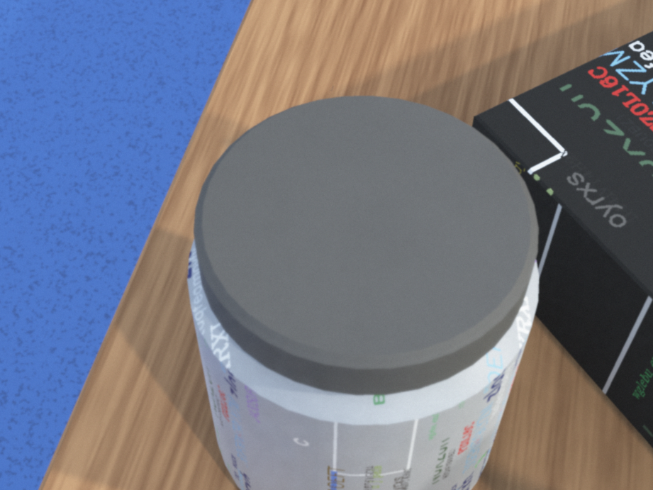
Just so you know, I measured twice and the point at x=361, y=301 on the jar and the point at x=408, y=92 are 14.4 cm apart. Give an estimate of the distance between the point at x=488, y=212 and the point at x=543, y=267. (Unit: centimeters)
6.8
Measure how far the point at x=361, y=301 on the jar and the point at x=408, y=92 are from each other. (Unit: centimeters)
14.4
